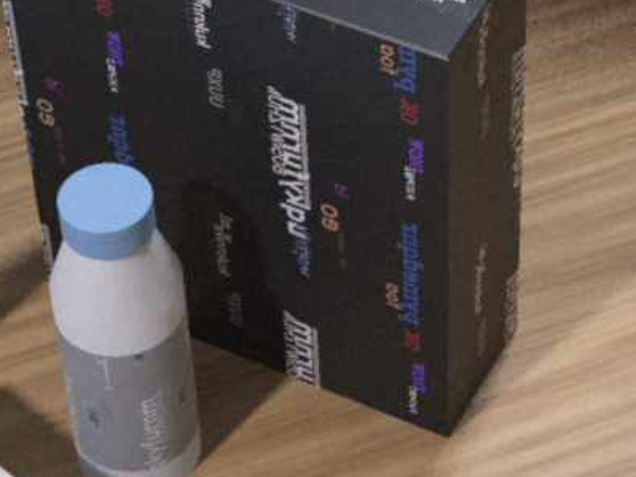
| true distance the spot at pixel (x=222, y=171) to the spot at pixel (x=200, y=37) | 6.1cm |
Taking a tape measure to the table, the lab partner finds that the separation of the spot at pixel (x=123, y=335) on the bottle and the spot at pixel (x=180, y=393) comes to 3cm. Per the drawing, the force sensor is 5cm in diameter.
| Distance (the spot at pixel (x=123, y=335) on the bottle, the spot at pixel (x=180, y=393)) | 3cm |
